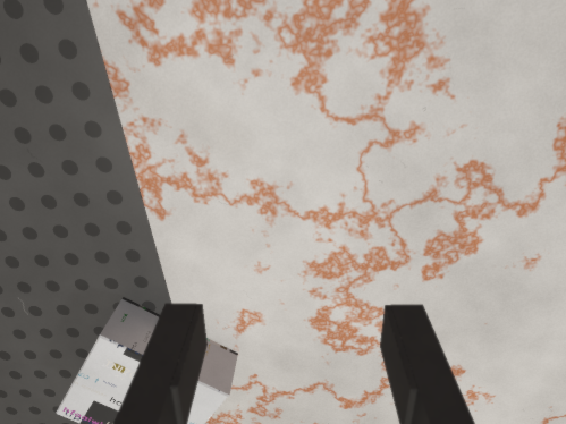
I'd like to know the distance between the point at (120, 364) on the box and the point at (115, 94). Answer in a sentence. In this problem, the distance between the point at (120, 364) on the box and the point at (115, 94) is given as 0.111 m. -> No need to estimate: it's 0.111 m.
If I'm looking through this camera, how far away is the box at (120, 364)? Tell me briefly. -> Depth: 0.178 m.
